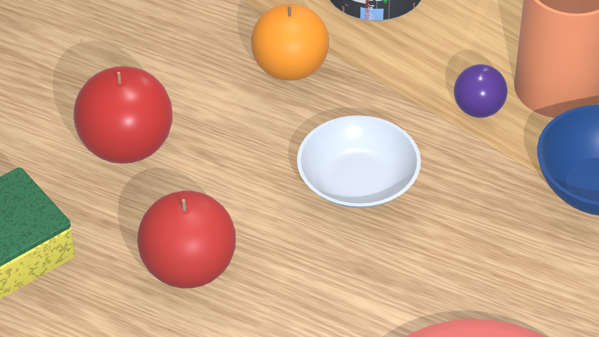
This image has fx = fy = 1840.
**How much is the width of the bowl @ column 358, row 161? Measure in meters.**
0.09 metres

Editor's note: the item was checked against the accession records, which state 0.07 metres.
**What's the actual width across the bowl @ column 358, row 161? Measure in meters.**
0.07 metres

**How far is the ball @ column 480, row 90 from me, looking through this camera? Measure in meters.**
1.07 metres

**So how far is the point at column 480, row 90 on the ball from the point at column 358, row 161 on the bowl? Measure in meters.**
0.08 metres

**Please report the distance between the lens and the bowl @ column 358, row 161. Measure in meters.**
1.07 metres

